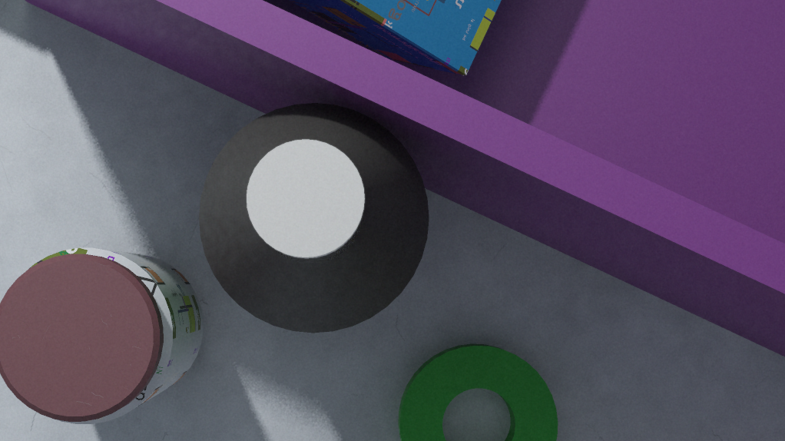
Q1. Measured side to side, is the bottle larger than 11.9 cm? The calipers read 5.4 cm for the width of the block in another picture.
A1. No

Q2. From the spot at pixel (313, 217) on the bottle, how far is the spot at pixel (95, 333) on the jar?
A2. Looks like 17.6 cm.

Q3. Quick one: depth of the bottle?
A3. 38 cm or so.

